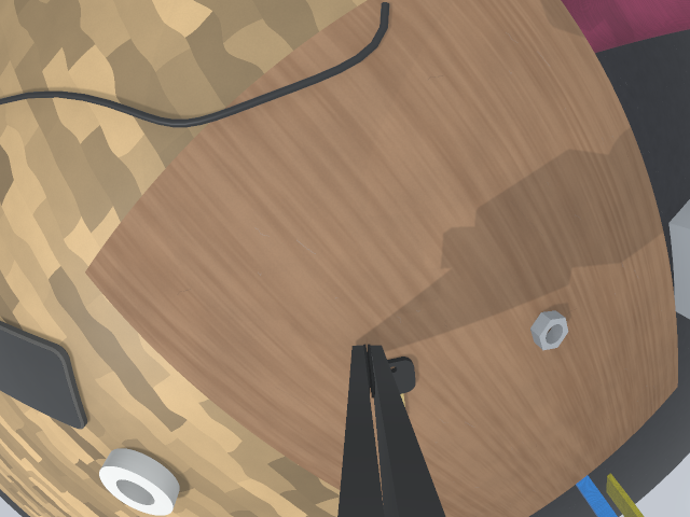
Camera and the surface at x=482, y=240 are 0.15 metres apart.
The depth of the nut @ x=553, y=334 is 0.165 metres.
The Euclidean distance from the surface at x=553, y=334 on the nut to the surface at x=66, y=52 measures 0.312 metres.
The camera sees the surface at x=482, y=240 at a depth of 0.15 metres.
